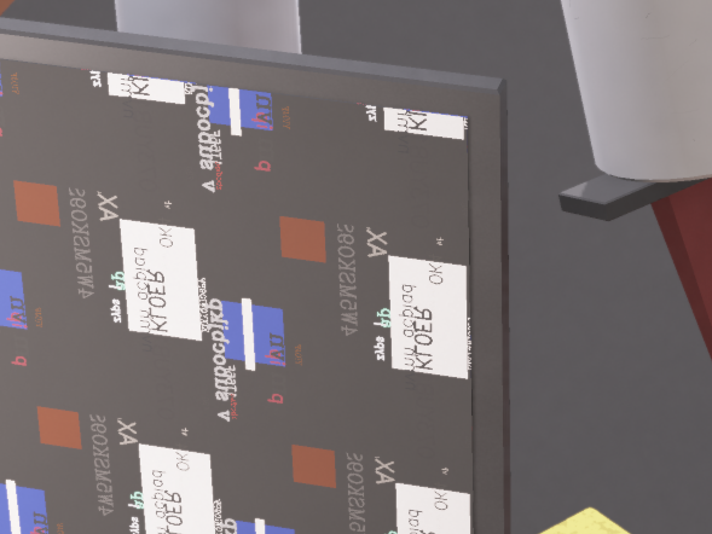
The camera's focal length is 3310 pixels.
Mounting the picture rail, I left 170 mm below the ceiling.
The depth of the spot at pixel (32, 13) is 1919 mm.
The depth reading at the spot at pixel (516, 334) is 1633 mm.
